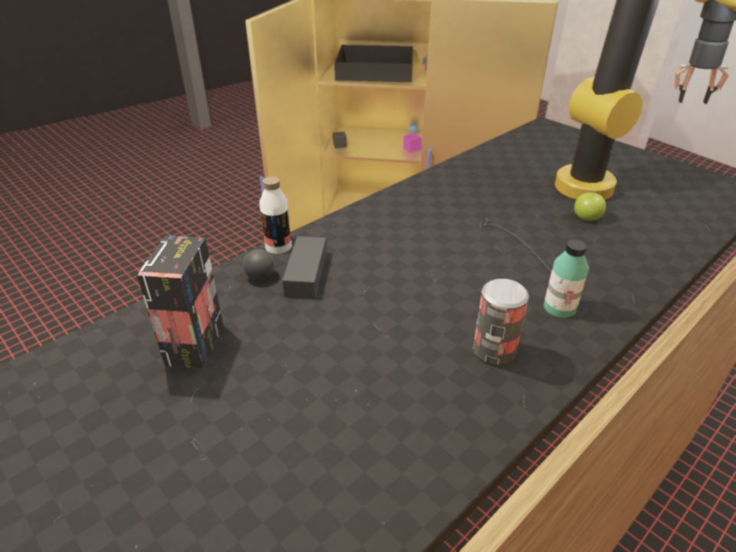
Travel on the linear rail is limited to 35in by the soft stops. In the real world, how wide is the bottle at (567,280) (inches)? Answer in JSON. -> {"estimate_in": 2}
